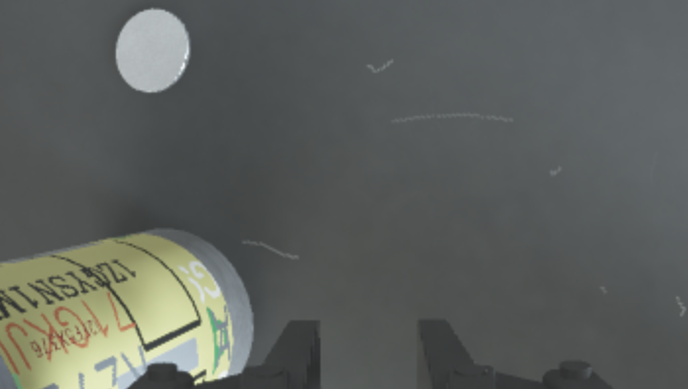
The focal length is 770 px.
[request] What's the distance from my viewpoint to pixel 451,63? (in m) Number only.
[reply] 0.2
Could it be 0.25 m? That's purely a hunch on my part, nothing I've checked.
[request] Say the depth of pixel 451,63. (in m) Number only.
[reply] 0.2
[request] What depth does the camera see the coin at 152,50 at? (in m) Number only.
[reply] 0.222
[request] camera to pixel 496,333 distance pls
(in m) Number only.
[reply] 0.202
